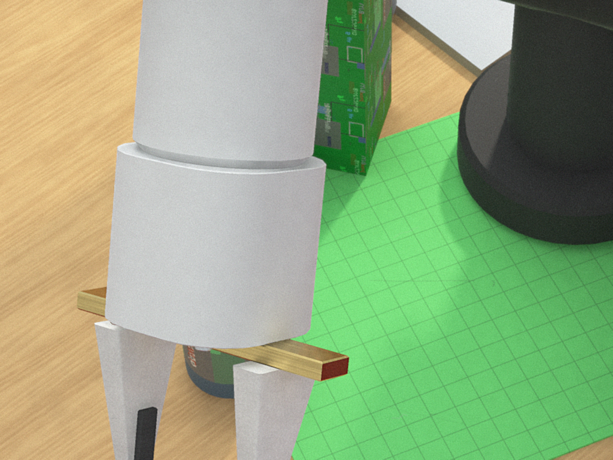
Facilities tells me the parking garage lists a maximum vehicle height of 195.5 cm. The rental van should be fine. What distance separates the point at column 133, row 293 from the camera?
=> ~53.9 cm
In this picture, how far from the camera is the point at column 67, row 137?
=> ~114.8 cm
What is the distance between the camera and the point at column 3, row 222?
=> ~110.9 cm
